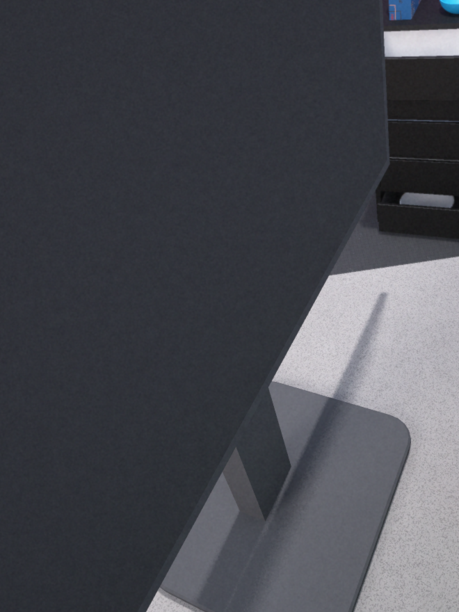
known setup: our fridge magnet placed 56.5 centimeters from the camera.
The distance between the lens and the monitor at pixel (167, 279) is 30.8 centimeters.
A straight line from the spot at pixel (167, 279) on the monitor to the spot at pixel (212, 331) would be 6.2 centimeters long.
